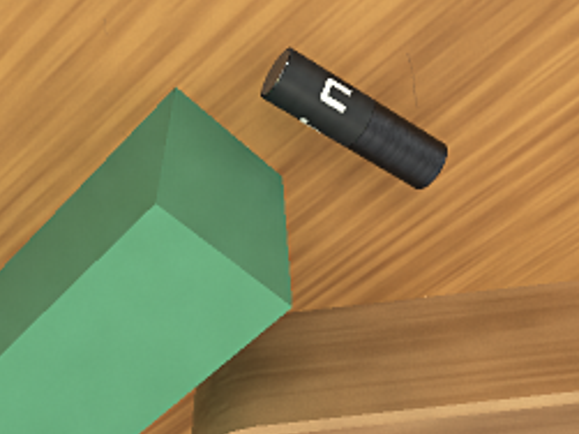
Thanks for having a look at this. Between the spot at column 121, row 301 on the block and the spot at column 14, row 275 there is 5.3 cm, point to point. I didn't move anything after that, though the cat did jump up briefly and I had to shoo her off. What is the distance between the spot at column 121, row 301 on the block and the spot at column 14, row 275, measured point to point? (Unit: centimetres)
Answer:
5.3
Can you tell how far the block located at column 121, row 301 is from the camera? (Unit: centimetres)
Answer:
16.2
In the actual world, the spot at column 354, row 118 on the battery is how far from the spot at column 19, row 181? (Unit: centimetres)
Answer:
8.4
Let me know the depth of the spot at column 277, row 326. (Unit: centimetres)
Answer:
22.7
